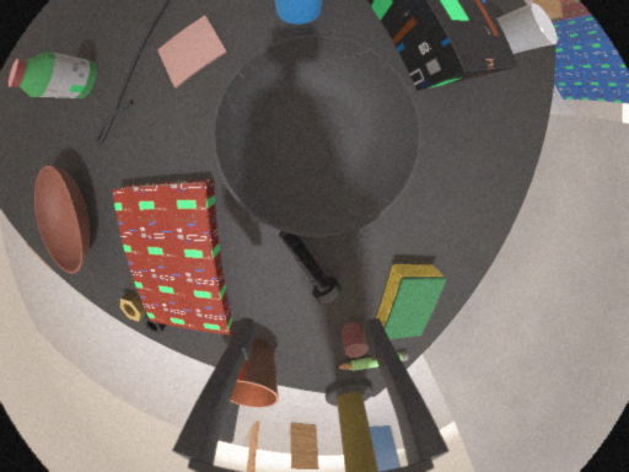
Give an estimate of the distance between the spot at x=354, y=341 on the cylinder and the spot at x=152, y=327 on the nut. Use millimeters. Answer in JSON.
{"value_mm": 296}

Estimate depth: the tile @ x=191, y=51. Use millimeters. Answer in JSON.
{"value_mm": 139}

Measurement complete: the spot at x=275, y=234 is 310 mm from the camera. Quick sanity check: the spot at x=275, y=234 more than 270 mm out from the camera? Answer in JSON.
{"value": true}

